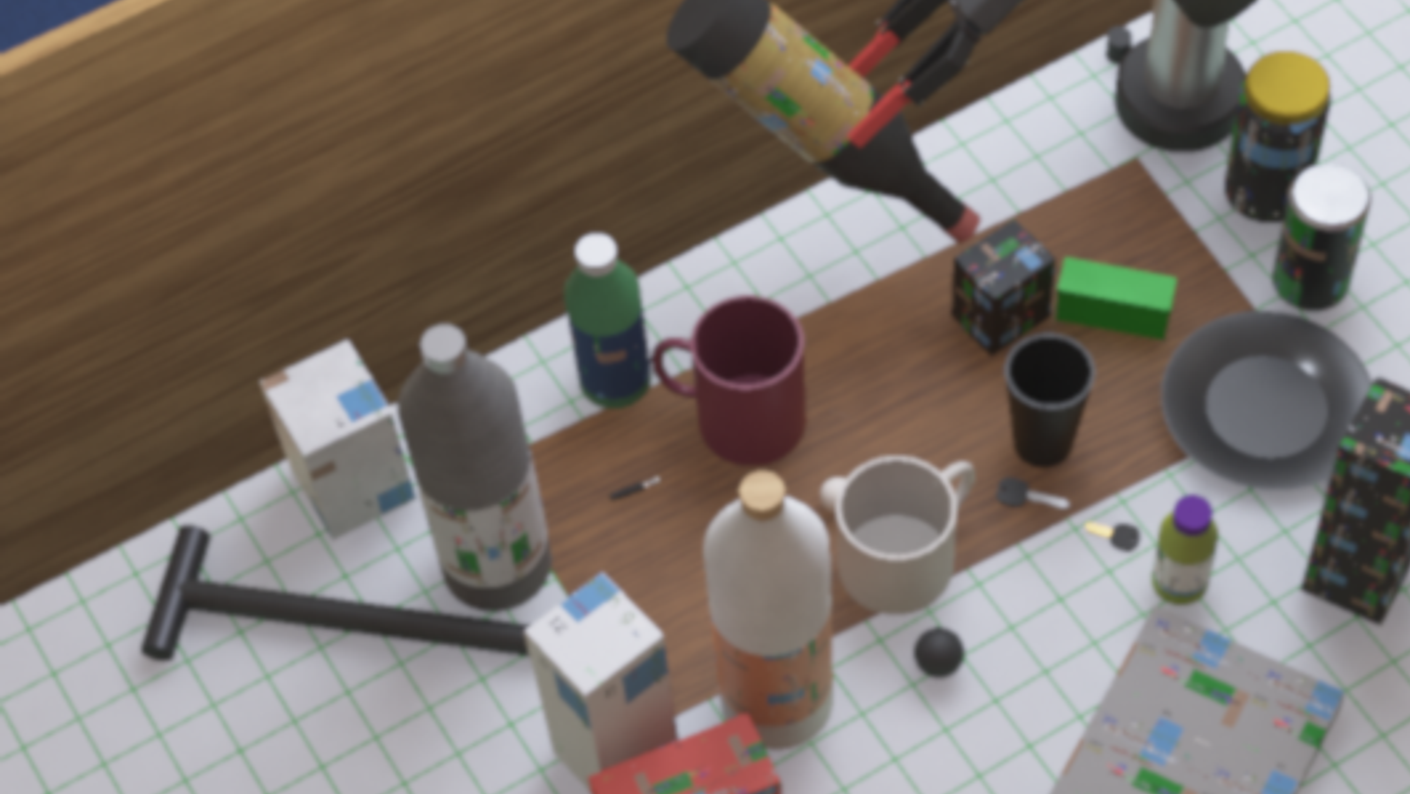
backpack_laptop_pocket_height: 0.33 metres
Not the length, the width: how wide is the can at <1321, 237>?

0.06 metres

